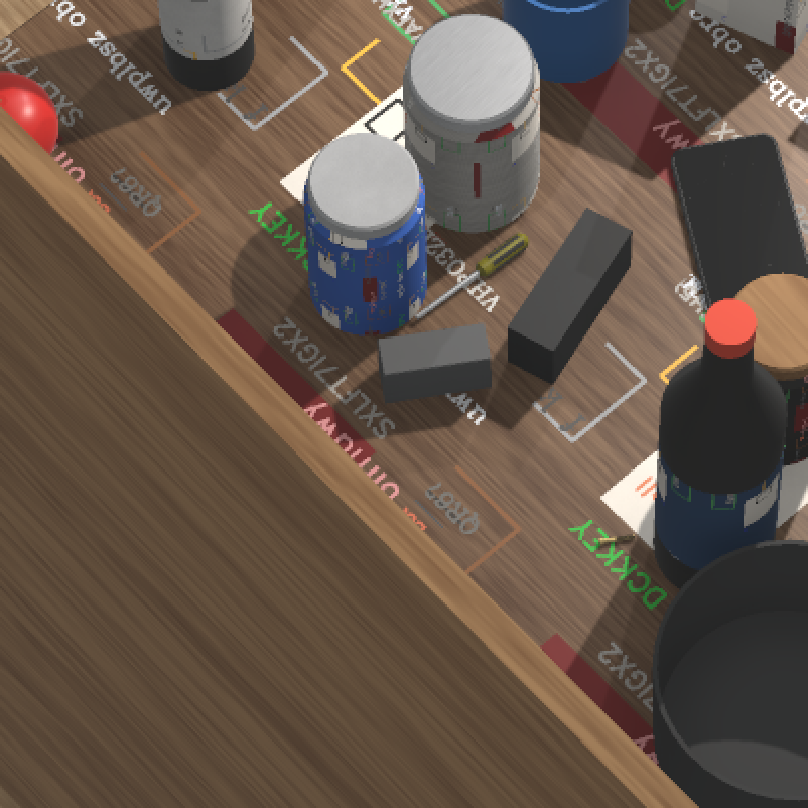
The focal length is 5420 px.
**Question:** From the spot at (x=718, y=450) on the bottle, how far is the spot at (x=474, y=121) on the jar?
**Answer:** Approximately 1 ft

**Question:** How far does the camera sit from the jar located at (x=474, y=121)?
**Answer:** Approximately 11.1 ft

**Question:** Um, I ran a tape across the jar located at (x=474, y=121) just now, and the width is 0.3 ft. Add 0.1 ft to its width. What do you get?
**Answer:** 0.4 ft

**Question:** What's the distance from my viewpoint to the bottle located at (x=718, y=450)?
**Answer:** Approximately 11.3 ft

